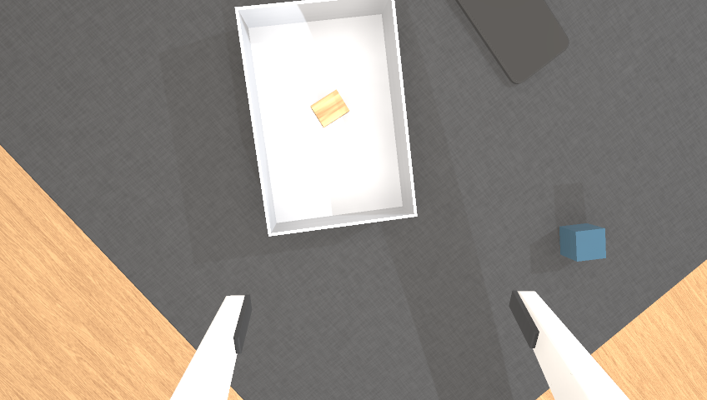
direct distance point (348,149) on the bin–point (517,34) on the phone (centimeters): 20.8
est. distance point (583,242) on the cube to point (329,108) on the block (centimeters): 29.3
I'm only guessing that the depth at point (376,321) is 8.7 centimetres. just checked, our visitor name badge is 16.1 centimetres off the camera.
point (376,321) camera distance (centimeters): 48.8
